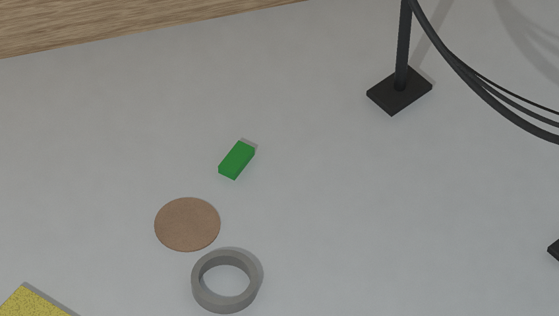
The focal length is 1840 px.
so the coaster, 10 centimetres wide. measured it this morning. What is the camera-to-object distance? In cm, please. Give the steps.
Physical span ≈ 10.0 cm (as stated)
Edge pixels: (154, 224), (219, 224)
Span in pixels = 219 - 154 = 65 px
Distance = focal length × physical span / span in pixels = 1840 × 10.0 / 65 = 283.1 cm
